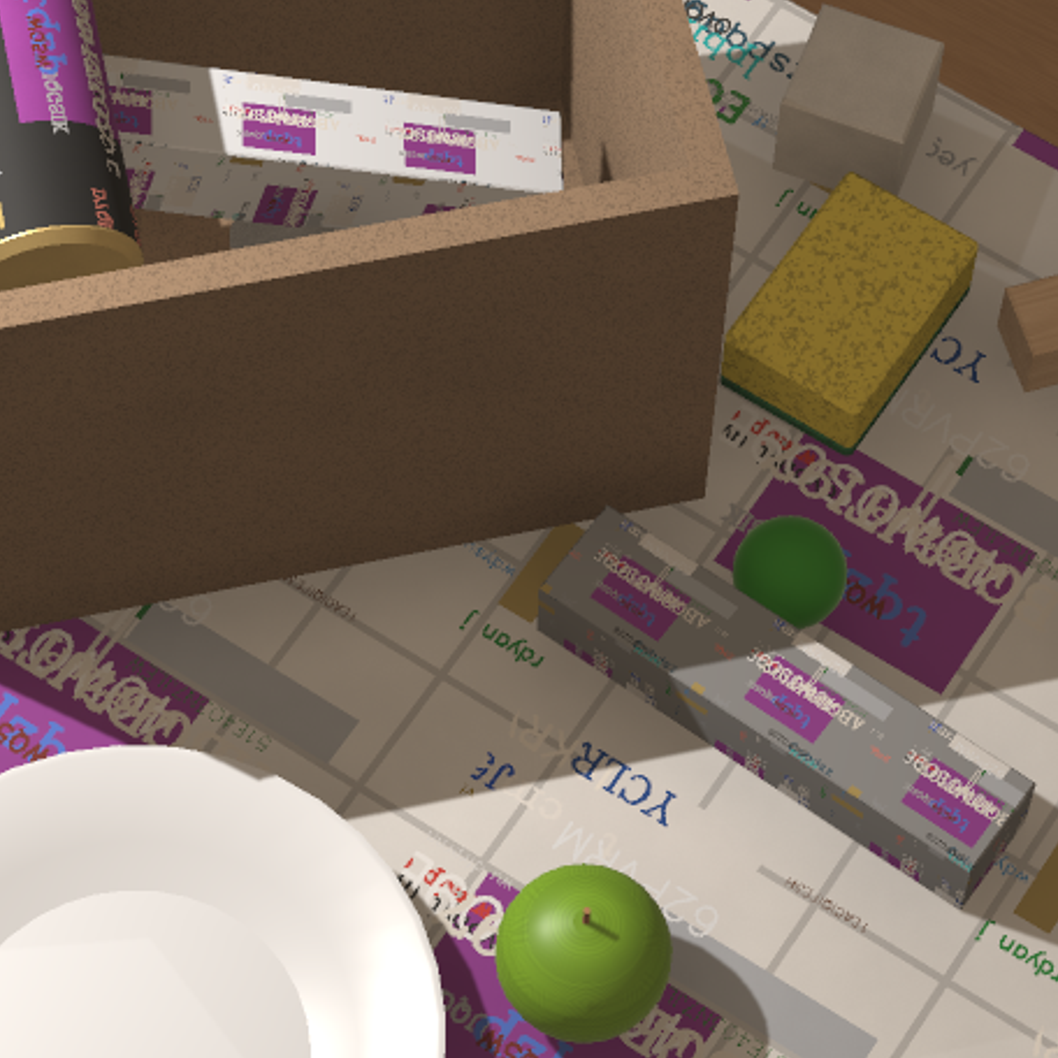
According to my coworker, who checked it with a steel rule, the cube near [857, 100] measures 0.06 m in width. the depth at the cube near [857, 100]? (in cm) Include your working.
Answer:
Actual size ≈ 6.0 cm (given)
Opposite edges: (789, 83), (924, 127)
Apparent size = √((924 − 789)² + (127 − 83)²) = 142 px
Focal length ≈ 4440 px
Depth = focal length × actual size / apparent size = 4440 × 6.0 / 142 = 187.6 cm
